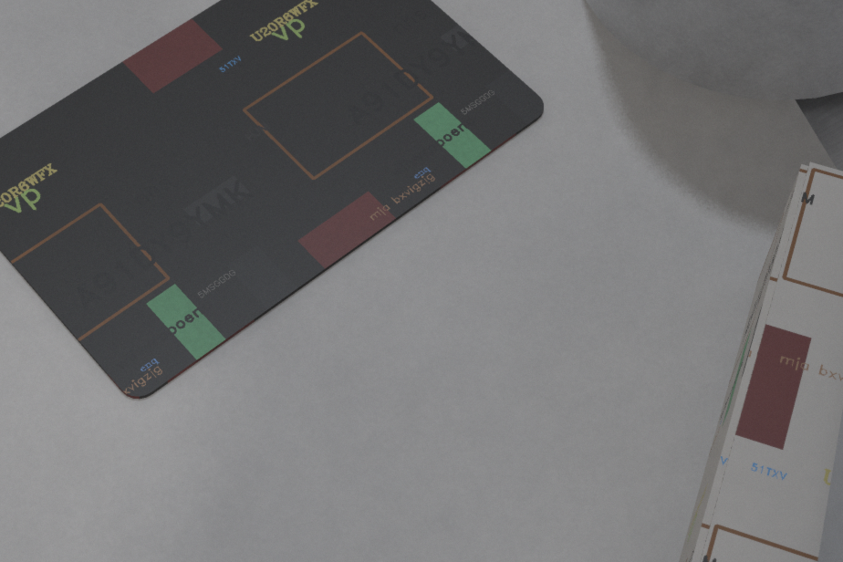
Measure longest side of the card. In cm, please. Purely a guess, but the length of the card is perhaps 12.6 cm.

8.6 cm.

